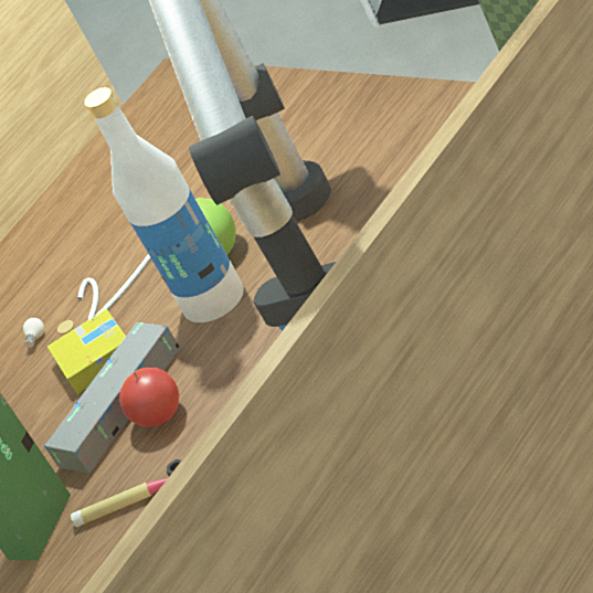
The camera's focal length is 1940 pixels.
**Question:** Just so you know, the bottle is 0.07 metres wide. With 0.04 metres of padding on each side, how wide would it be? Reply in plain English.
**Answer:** It works out to 0.15 metres.

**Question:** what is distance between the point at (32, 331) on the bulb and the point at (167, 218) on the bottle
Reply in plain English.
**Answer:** Straight line: 0.27 metres.

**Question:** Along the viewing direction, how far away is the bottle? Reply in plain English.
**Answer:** 2 metres from the camera.

